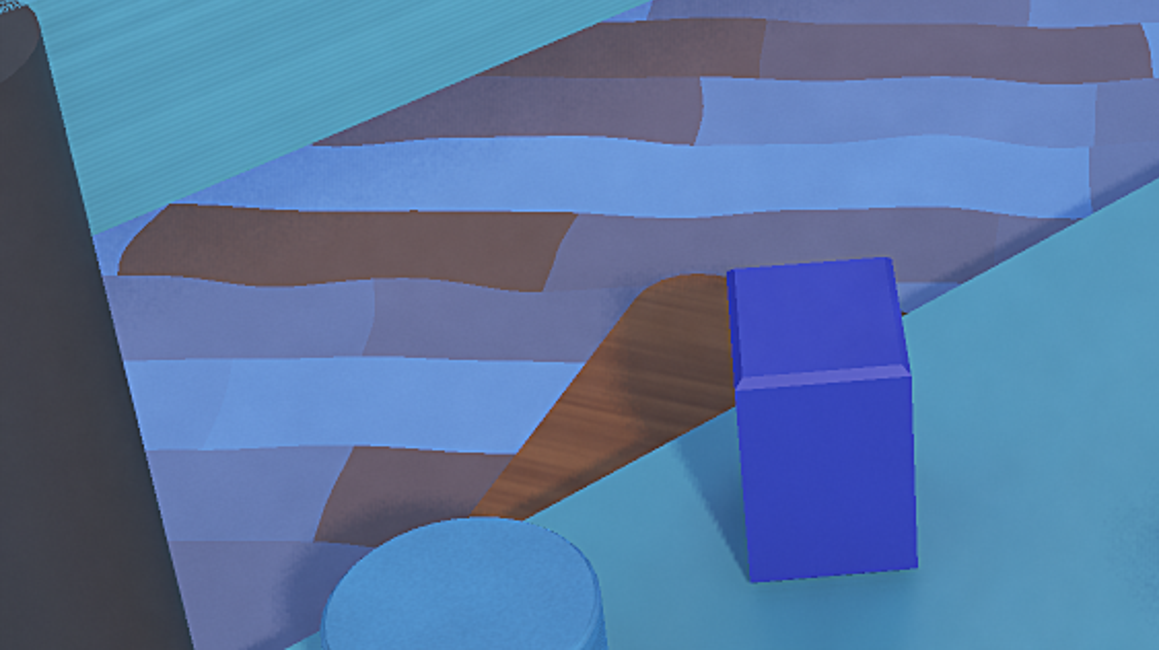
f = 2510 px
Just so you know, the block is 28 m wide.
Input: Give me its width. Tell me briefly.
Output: 28 m can't be right. It looks like about 28 millimeters.
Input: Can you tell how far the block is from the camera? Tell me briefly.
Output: About 402 millimeters from the camera.
